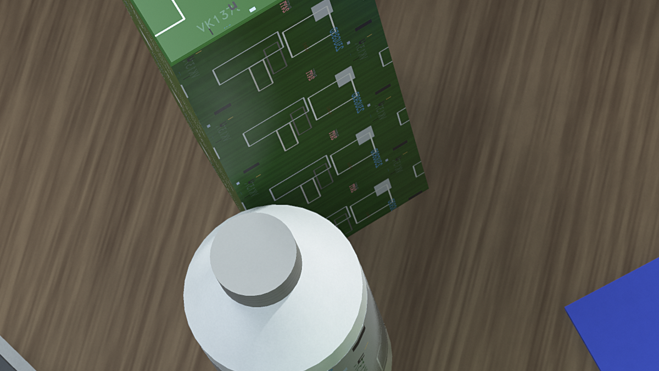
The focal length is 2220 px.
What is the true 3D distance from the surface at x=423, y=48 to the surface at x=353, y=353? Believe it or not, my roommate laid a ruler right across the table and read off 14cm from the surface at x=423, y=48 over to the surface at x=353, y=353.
14cm
